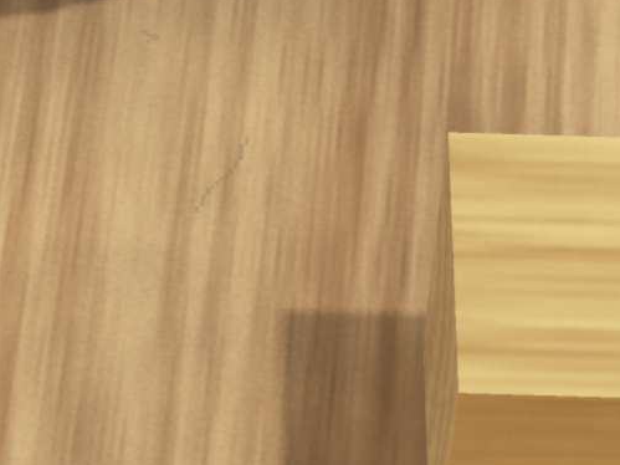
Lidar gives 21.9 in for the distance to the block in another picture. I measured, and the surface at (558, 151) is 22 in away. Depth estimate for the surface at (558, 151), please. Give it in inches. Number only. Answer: 22
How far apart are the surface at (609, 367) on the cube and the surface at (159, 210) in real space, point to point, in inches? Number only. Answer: 3.9
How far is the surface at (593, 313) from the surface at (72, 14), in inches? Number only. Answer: 5.1
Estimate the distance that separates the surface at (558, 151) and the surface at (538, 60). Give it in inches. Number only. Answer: 3
